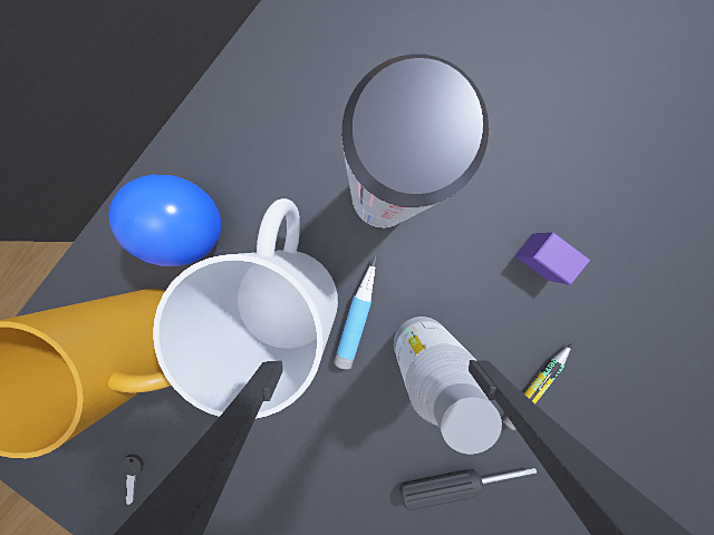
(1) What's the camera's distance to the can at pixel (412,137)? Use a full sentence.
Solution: The distance between the lens and the can at pixel (412,137) is 9 cm.
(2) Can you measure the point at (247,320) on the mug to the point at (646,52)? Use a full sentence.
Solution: Measured in 3D, the distance from the point at (247,320) on the mug to the point at (646,52) is 39.9 cm.
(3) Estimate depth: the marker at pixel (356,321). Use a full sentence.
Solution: The z-distance from the camera to the marker at pixel (356,321) is 21.7 cm.
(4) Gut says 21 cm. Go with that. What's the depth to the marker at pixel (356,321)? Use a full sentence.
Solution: The range from the camera to the marker at pixel (356,321) is 21.7 cm.
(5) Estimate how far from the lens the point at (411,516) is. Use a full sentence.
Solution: The camera is separated from the point at (411,516) by 25.1 cm.
